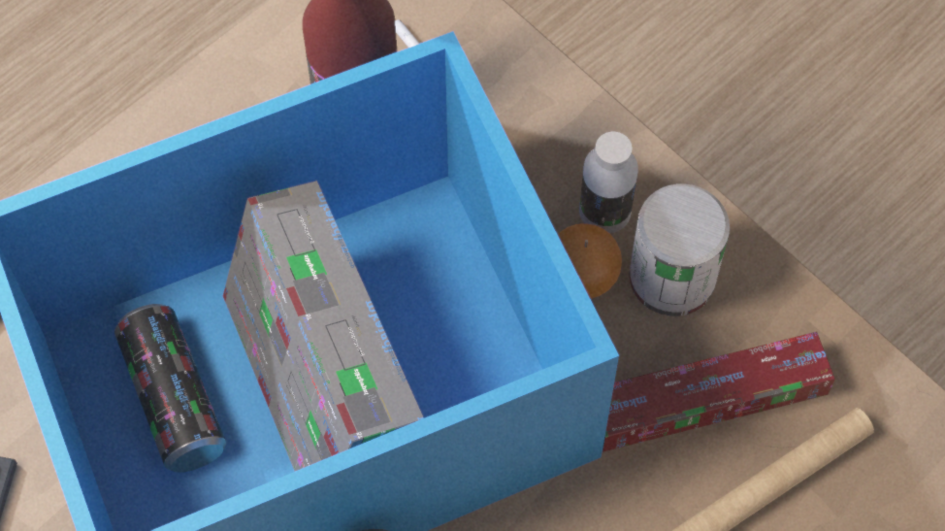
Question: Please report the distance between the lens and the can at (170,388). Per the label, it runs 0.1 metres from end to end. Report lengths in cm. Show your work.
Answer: Actual size = 10.0 cm, as given
Edges: (138, 308), (200, 467)
Apparent size = √((200 - 138)² + (467 - 308)²) = 171 px
Focal length ≈ 1920 px
Depth = focal length · actual size / apparent size = 1920 · 10.0 / 171 = 112.3 cm
